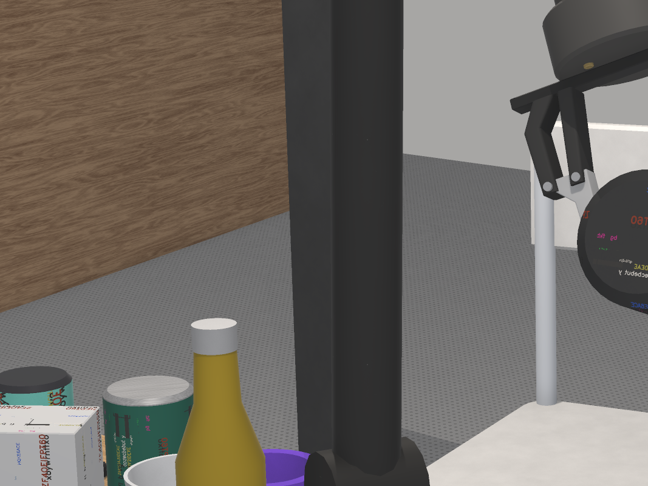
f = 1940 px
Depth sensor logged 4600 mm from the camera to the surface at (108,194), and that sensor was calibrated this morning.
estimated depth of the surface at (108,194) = 4600 mm
